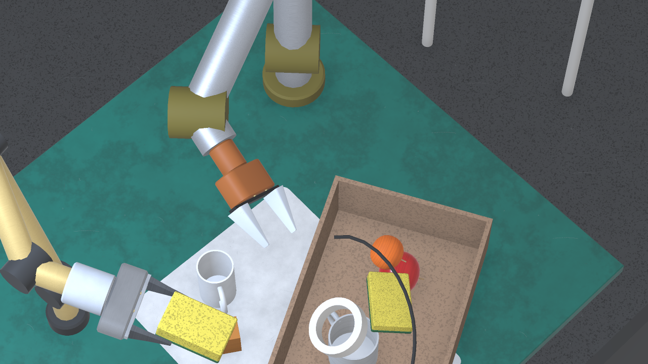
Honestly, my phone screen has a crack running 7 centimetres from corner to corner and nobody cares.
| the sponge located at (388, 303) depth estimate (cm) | 320 |
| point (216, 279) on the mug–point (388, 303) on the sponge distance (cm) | 35 |
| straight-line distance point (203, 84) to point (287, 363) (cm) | 53 |
